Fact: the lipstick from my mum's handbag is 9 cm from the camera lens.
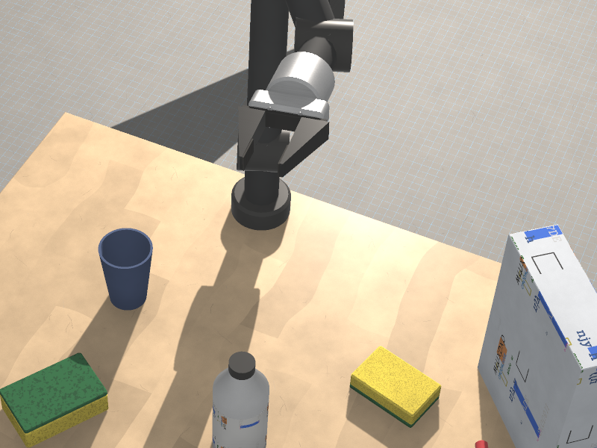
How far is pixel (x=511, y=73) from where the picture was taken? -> 334 cm
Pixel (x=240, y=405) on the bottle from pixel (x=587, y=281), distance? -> 41 cm
